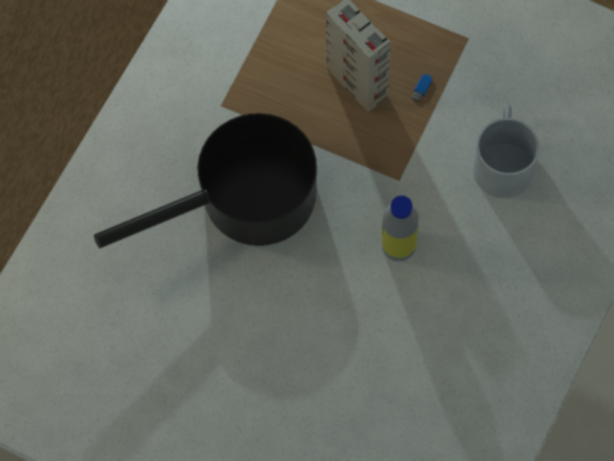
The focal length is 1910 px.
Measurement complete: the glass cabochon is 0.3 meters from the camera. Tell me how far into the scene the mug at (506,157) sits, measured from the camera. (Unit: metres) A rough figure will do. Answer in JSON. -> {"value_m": 2.8}
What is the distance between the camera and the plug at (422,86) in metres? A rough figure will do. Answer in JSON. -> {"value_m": 2.8}
